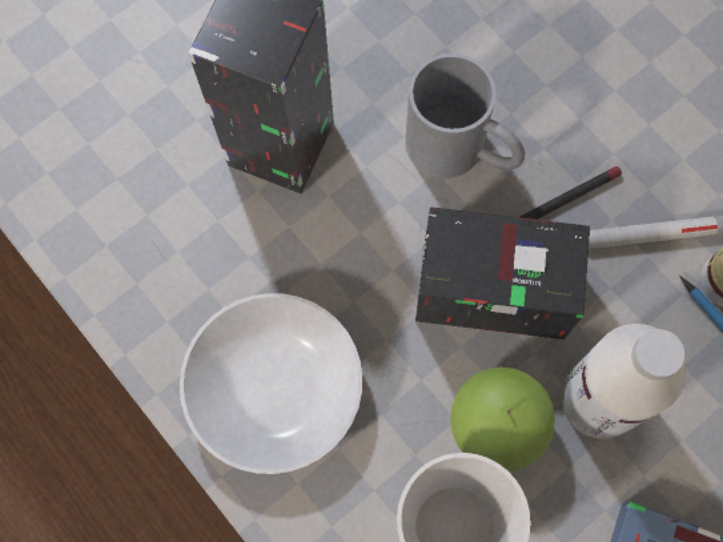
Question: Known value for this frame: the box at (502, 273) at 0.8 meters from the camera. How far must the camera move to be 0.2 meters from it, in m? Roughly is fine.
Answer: 0.6 meters

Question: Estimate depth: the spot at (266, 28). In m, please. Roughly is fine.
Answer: Approximately 0.73 meters

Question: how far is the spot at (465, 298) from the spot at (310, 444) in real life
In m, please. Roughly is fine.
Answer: Approximately 0.17 meters

